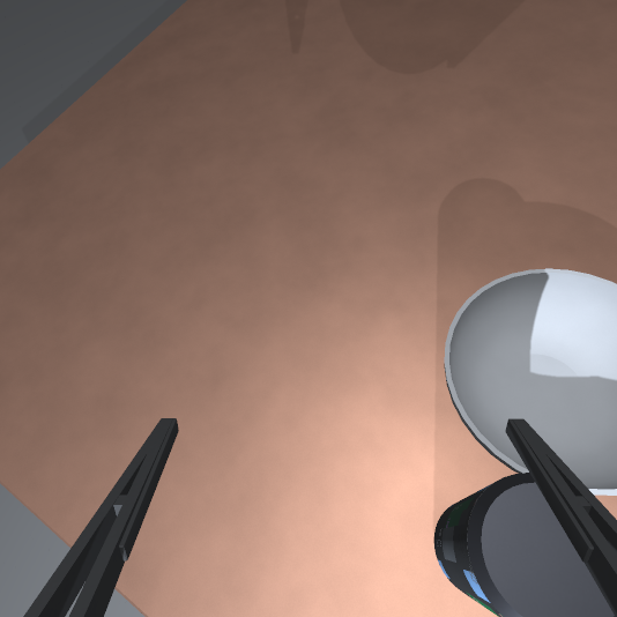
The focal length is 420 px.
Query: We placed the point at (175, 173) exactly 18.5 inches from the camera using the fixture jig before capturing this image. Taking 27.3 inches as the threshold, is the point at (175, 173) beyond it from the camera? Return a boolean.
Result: False
